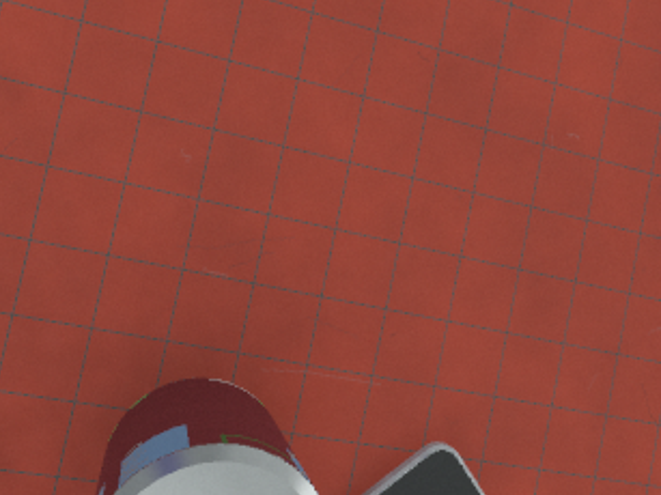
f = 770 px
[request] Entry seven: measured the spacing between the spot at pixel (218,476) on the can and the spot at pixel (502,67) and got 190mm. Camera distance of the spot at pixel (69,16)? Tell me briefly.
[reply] It's 262mm away.
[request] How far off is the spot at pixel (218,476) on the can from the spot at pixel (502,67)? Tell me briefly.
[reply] No need to estimate: it's 190mm.
